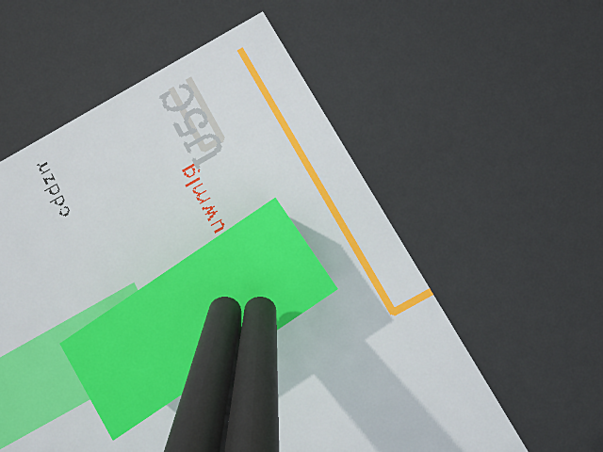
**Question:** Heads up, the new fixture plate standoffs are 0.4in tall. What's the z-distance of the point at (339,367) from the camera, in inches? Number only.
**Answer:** 7.6

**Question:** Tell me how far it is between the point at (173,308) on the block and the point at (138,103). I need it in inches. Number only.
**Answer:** 4.9

